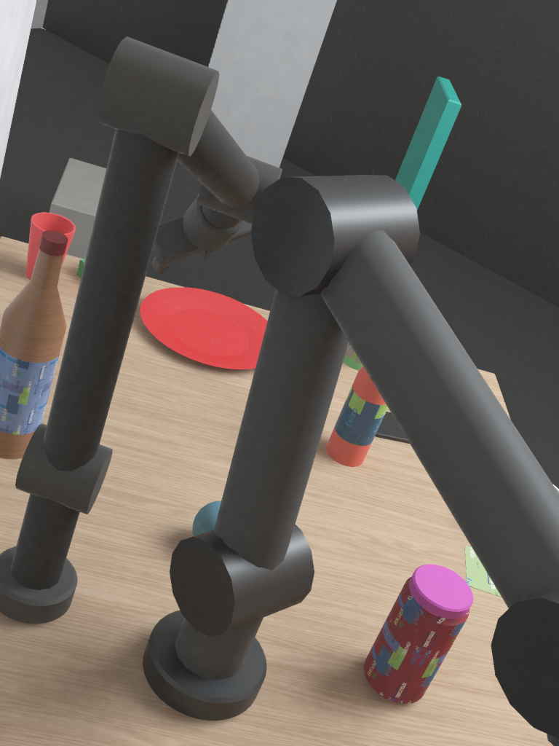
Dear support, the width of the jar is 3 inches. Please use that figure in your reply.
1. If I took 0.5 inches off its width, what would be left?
2.5 inches
